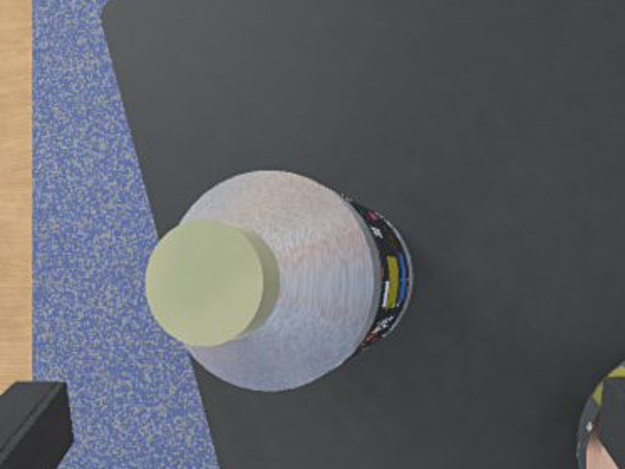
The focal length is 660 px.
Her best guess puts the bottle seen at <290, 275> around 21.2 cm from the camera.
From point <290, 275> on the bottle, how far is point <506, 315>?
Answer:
14 cm.
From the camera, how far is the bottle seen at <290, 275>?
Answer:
17.1 cm.
